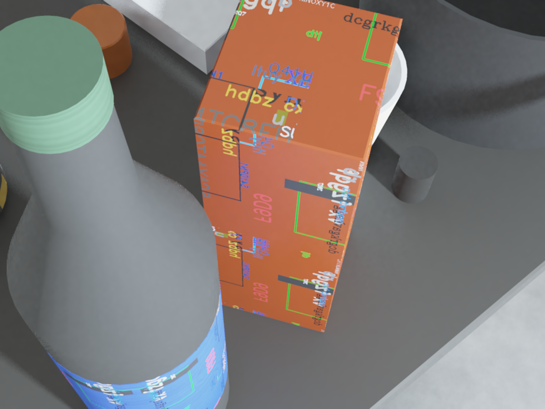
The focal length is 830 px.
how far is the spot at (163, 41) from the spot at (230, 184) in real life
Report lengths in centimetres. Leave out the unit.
25

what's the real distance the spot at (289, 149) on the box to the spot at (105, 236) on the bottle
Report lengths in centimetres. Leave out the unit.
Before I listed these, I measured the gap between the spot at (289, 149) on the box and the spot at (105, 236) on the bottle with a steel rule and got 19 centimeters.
19

